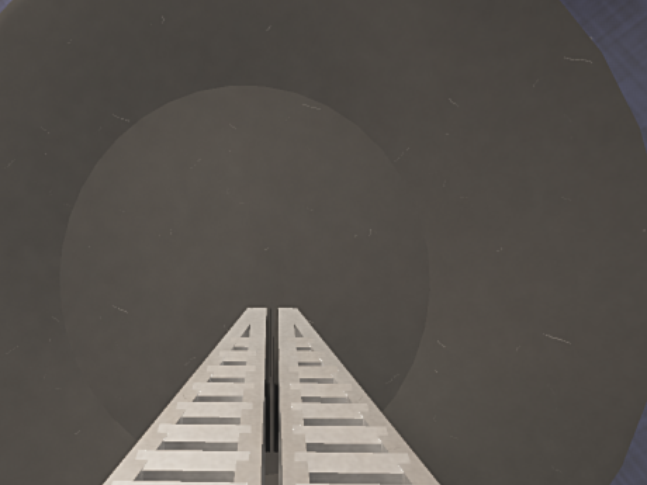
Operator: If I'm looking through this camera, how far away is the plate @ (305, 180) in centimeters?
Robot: 12.1 cm
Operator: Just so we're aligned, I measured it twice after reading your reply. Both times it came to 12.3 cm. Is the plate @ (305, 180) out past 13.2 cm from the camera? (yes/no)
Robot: no
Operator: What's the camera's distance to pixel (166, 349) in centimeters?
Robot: 12.5 cm
